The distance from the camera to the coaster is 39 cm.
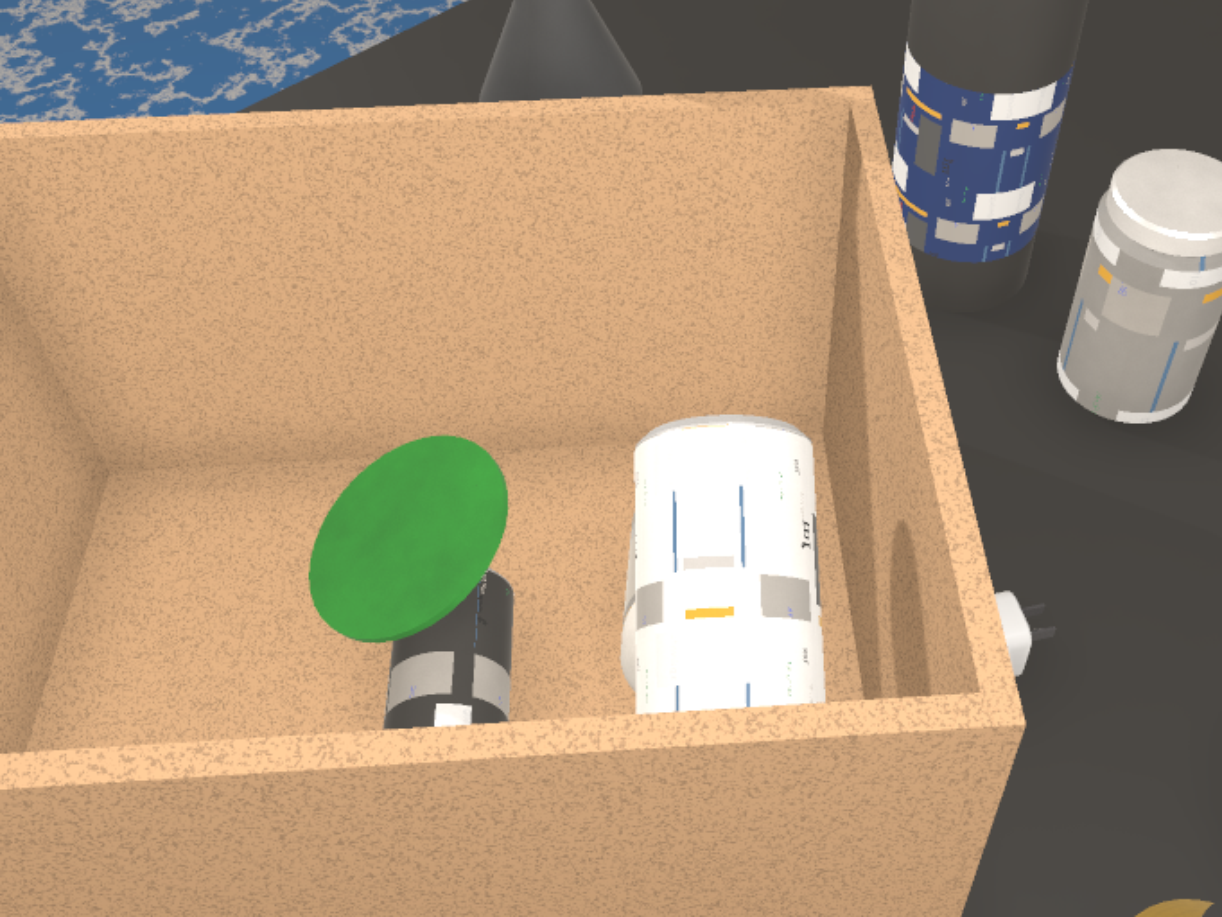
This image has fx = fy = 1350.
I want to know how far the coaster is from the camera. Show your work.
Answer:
Distance from the camera: about 39.0 cm (your figure)
No estimate is needed, so the answer is 39.0 cm.
